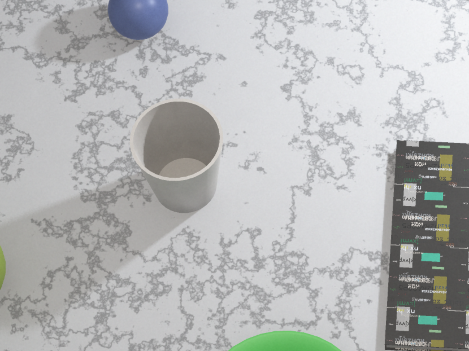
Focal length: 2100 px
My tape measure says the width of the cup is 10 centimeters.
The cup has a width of 10 centimeters.
